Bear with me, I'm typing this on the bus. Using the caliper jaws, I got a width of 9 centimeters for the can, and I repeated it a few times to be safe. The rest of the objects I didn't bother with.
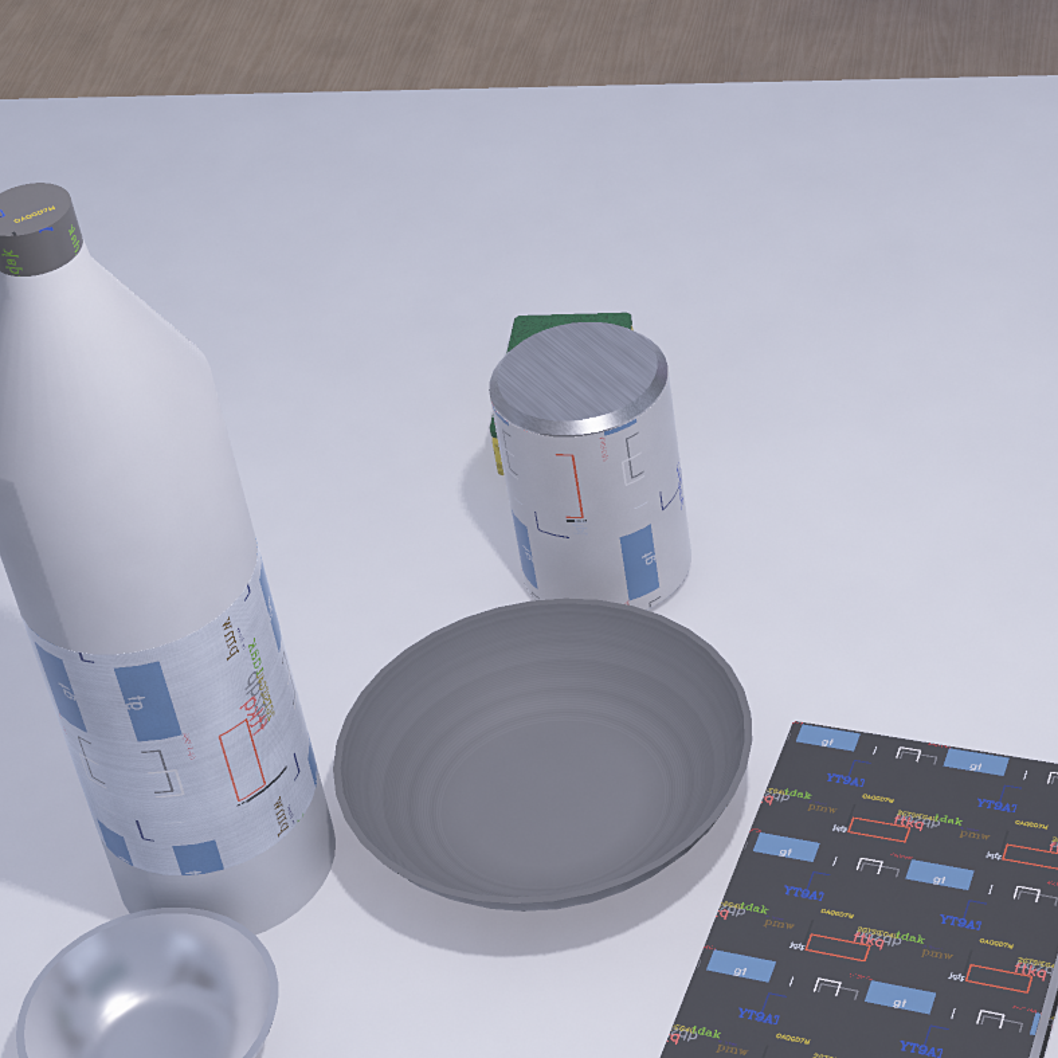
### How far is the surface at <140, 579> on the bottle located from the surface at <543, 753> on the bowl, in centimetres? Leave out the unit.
29

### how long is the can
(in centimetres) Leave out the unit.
15

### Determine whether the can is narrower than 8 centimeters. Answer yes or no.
No

